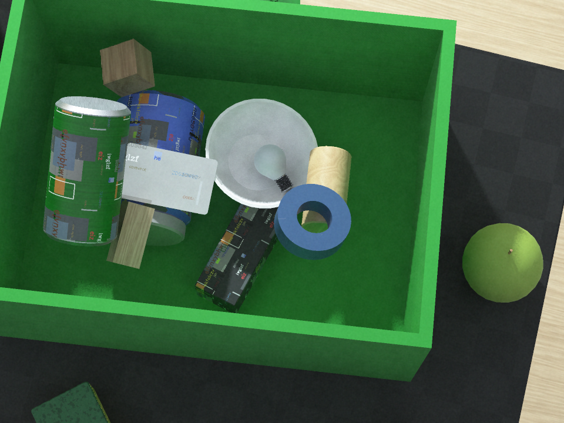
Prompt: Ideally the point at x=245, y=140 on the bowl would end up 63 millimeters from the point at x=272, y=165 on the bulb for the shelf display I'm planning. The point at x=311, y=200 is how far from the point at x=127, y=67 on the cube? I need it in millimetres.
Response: I get 216 millimeters.

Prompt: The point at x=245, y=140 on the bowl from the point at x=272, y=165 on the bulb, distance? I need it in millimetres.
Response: ~53 millimeters

